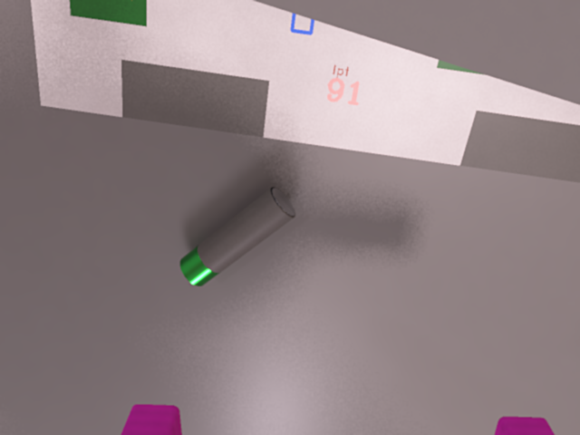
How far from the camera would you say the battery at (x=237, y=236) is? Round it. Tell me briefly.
Maybe 0.18 m.
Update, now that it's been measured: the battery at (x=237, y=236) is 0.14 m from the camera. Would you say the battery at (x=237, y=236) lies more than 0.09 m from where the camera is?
Yep.
